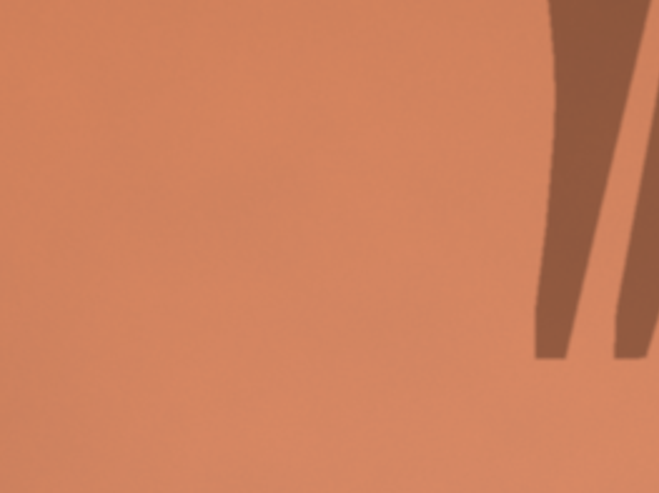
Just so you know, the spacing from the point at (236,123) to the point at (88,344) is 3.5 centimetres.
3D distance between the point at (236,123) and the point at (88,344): 3.5 centimetres
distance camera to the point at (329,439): 17.5 centimetres
